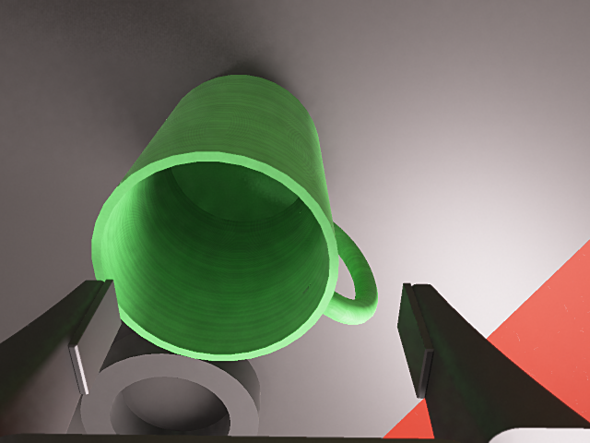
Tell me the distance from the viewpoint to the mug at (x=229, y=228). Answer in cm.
Depth: 26.8 cm.
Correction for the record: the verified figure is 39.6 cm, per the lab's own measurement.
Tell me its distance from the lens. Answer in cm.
I'll go with the given 39.6 cm.
